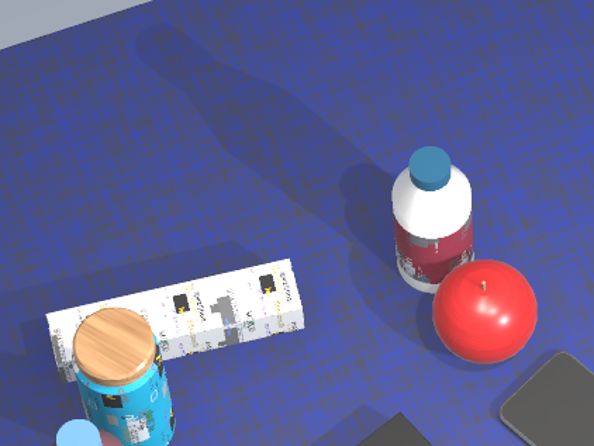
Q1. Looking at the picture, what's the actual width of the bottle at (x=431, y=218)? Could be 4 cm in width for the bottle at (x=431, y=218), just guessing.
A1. 5 cm.

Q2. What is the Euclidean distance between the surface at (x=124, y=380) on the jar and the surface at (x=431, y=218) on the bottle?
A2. 26 cm.

